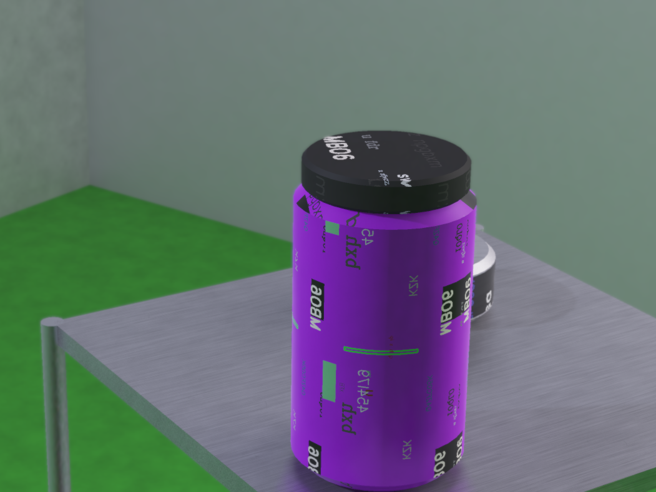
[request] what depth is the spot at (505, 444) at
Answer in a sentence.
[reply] It's 819 millimeters away.
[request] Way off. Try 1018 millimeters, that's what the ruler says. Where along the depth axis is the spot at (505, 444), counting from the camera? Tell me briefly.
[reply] 1018 millimeters, going by the figure you gave.
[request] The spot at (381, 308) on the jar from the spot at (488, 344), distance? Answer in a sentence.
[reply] I get 253 millimeters.
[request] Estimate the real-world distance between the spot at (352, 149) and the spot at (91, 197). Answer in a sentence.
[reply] It comes to 4960 millimeters.
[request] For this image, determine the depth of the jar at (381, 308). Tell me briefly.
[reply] 914 millimeters.
